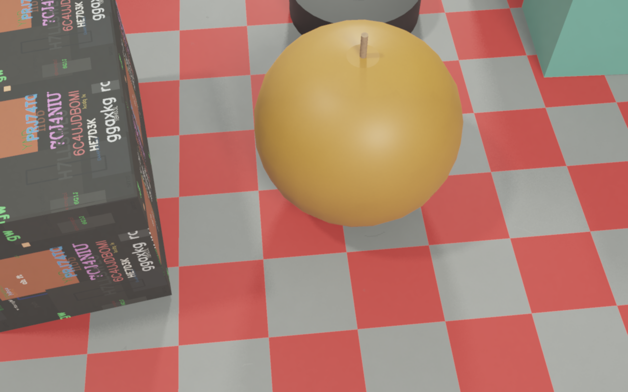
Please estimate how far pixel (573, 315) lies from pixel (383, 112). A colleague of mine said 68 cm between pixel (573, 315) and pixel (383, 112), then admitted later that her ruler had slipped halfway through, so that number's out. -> Approx. 11.4 cm
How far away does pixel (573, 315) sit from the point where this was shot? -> Approx. 29.1 cm
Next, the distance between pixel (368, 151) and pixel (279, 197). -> Approx. 7.5 cm
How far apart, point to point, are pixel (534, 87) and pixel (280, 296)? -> Approx. 16.4 cm
